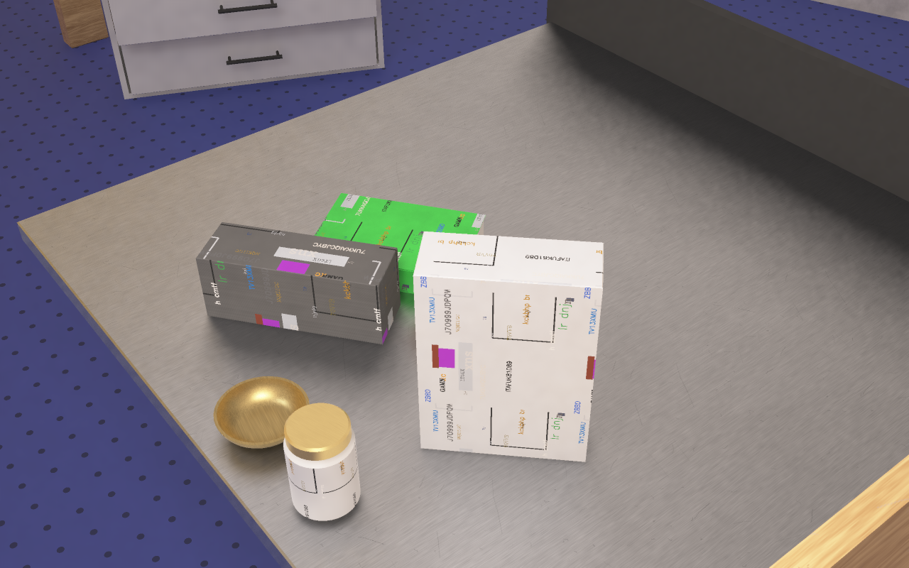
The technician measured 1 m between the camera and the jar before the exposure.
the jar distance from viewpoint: 1 m
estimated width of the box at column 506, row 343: 0.174 m
